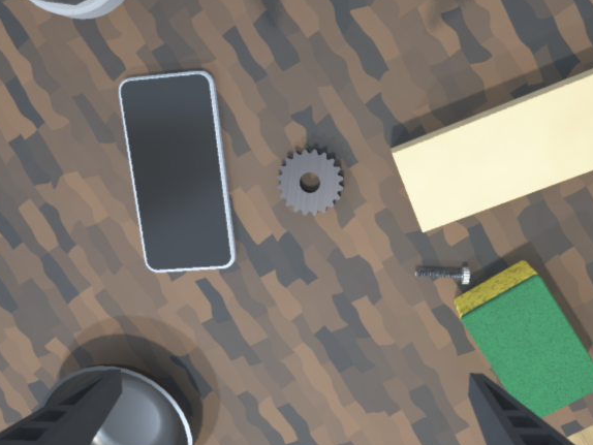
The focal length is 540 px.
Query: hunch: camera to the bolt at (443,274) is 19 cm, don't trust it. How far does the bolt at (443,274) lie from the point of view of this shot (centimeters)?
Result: Along the camera's viewing axis, the bolt at (443,274) is 38.4 cm out.
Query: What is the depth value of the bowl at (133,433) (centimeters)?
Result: Relative to the camera, the bowl at (133,433) sits at a depth of 45.3 cm.
